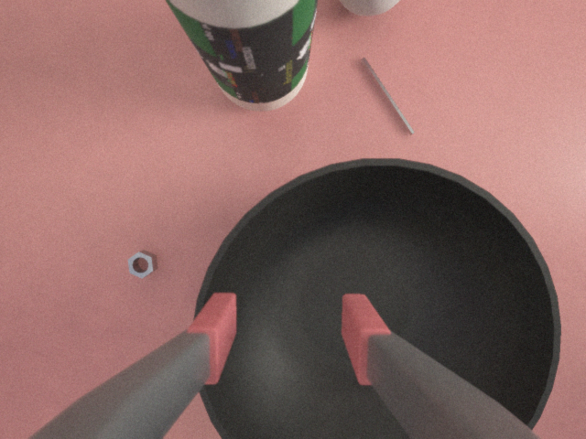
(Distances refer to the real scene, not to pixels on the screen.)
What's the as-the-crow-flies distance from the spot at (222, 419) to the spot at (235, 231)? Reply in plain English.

Around 81 mm, point to point.

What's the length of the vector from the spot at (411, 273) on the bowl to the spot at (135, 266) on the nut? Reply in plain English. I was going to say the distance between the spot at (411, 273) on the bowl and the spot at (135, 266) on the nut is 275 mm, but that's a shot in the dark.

approx 153 mm

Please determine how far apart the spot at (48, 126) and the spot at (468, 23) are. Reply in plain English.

That's roughly 235 mm.

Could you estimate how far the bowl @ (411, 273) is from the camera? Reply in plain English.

I'd estimate 178 mm.

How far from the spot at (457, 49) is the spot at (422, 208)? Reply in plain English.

Estimated: 93 mm.

